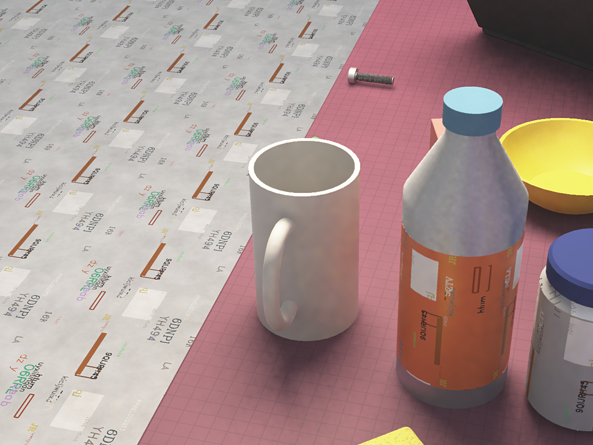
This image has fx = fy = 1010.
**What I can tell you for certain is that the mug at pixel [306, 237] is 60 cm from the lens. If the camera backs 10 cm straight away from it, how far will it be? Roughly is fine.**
70 cm

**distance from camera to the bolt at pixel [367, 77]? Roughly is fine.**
about 93 cm

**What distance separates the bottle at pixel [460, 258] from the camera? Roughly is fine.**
about 53 cm

